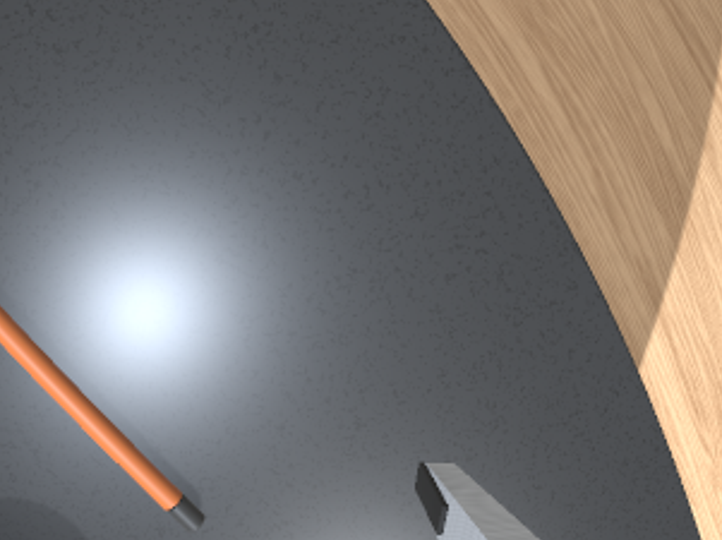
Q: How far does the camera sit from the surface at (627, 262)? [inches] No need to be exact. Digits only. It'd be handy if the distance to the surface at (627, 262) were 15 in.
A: 48
